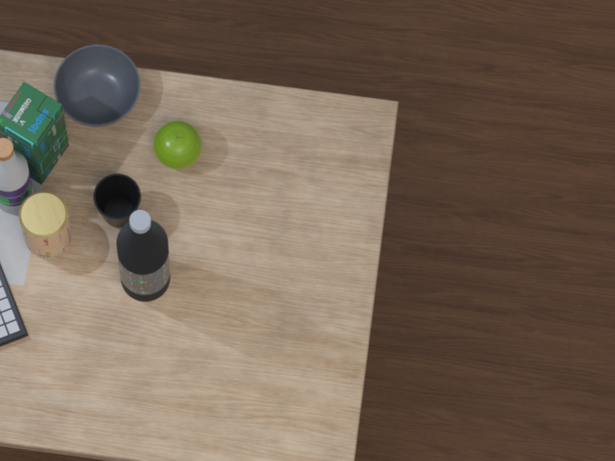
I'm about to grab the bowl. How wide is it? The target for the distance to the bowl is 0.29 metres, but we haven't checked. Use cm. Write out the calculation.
Depth: about 396.0 cm
Opposite edges: (54, 86), (140, 86)
Apparent size = 140 - 54 = 86 px
Focal length: about 2550 px
Physical size = depth * apparent size / focal length = 396.0 * 86 / 2550 = 13.4 cm
